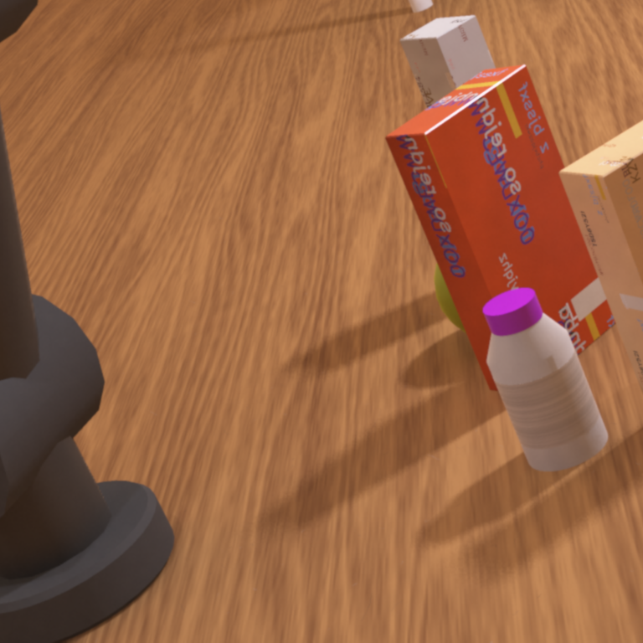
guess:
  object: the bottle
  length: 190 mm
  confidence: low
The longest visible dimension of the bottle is 103 mm.
